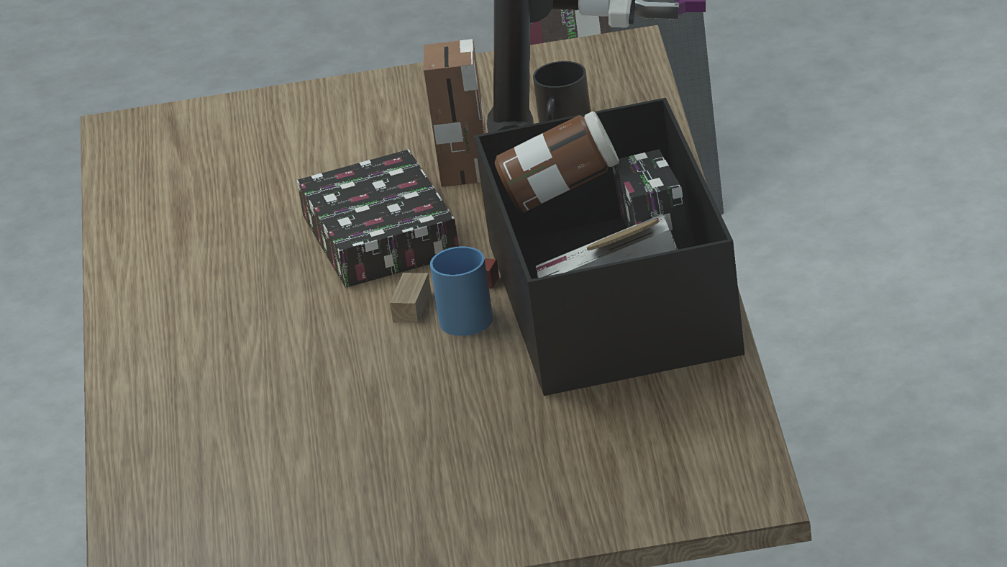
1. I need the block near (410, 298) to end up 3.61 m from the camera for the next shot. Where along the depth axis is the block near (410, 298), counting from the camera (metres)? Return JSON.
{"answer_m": 4.73}
